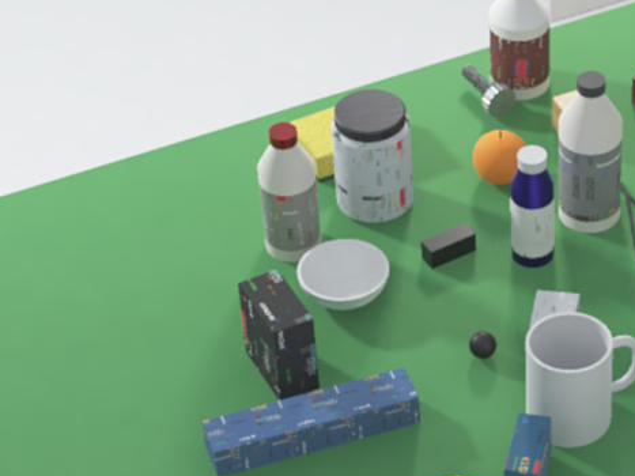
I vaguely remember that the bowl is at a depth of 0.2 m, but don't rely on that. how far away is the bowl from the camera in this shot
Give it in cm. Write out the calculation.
True span: about 9.2 cm
Edge pixels: (298, 274), (386, 274)
Span in the image = 386 - 298 = 88 px
Focal length: about 2430 px
Depth = focal length * true span / span in the image = 2430 * 9.2 / 88 = 254.0 cm
